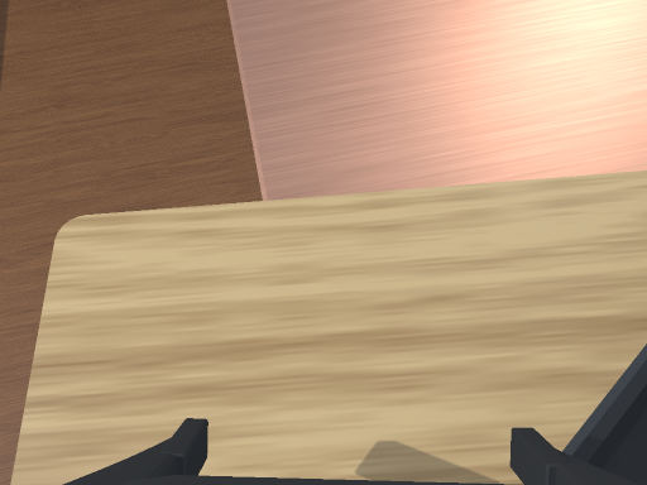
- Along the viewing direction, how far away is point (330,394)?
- about 7.4 inches
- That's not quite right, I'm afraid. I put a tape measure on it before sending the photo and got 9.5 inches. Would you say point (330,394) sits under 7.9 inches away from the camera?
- no
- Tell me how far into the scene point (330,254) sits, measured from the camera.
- about 10.7 inches
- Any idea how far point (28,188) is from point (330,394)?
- about 66 inches
